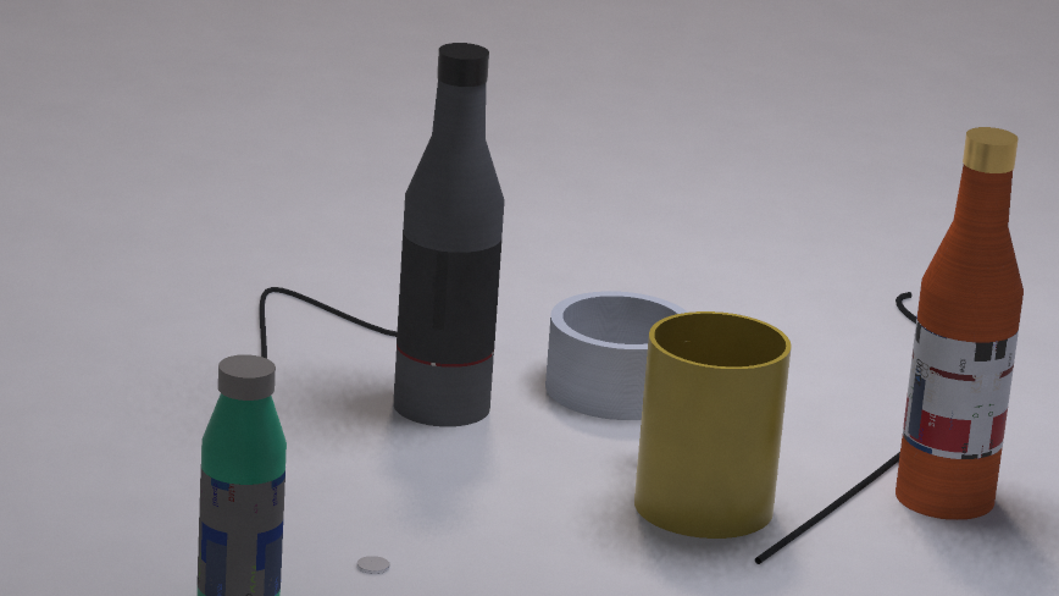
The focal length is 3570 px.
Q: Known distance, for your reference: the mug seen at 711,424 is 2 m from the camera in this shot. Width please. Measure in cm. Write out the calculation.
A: Depth ≈ 200.0 cm, as given
Endpoints: (642, 417), (781, 432)
Apparent size = √((781 - 642)² + (432 - 417)²) = 140 px
Physical size = depth · apparent size / focal length = 200.0 · 140 / 3570 = 7.8 cm
